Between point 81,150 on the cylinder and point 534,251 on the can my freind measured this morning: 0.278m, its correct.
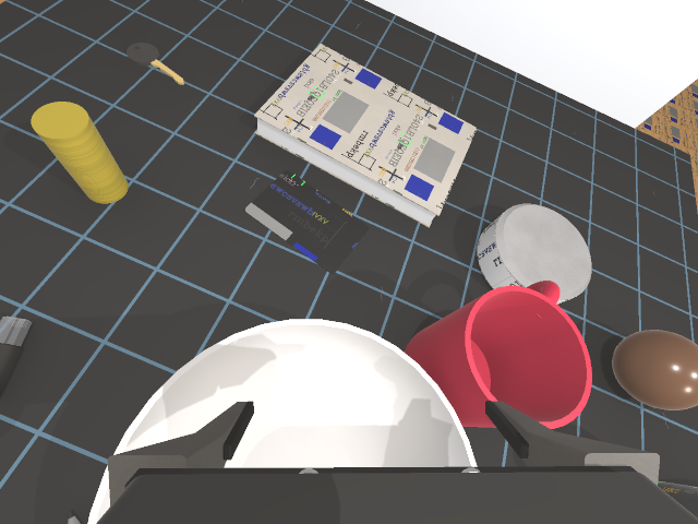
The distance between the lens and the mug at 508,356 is 0.21m.
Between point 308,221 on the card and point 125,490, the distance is 0.202m.
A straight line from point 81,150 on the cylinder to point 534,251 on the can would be 0.278m long.
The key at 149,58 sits 0.274m from the camera.
